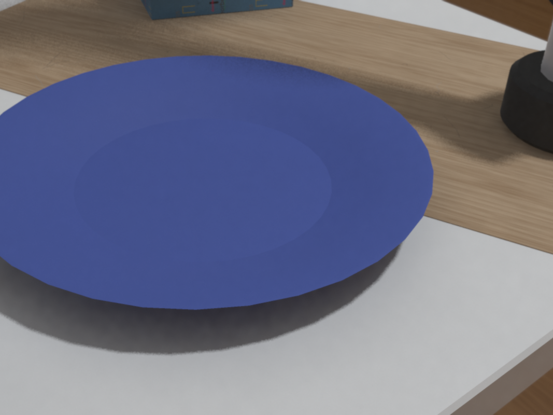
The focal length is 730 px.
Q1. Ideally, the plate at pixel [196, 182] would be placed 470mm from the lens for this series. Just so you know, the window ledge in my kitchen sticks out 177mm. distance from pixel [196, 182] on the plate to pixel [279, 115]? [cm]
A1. 7.9 cm.

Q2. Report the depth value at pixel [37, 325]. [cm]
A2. 29.1 cm.

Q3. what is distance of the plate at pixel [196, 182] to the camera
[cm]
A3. 36.9 cm.

